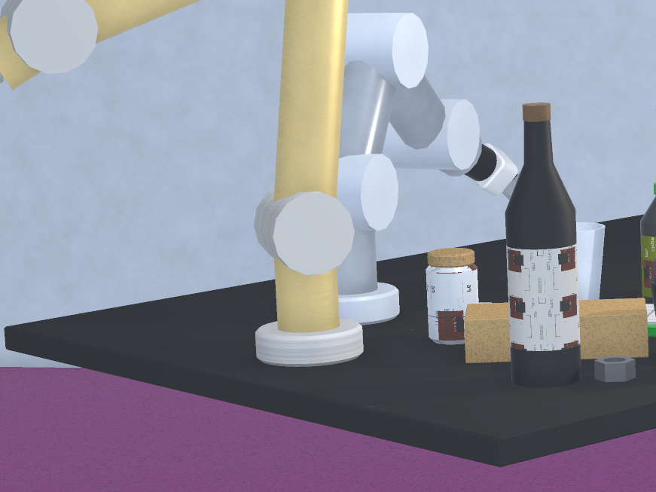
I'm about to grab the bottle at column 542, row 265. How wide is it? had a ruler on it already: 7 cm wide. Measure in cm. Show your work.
True size = 7.0 cm, as given
Answer: 7.0 cm
